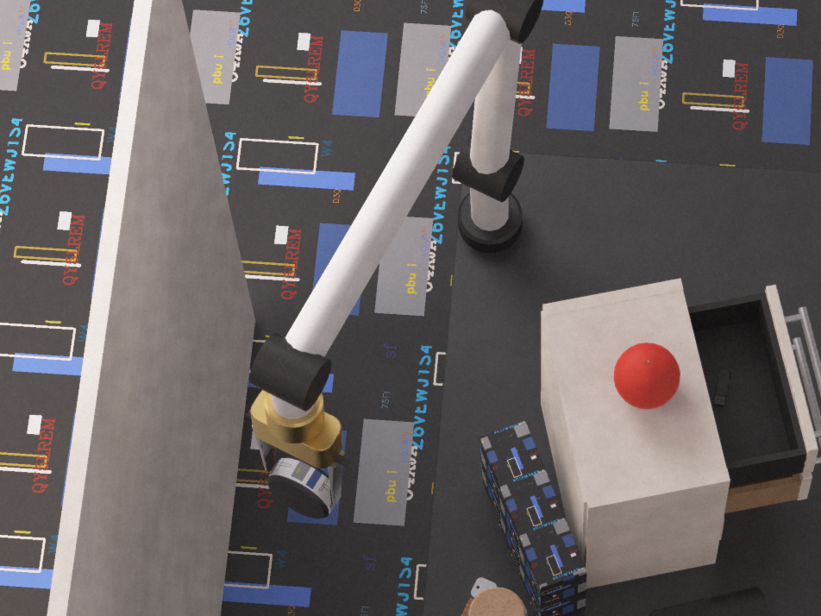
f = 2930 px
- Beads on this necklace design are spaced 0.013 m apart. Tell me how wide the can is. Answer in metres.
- ~0.08 m.
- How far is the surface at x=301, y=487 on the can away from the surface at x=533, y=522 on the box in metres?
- ~0.28 m.
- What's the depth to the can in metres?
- ~3.46 m.
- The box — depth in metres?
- ~3.48 m.
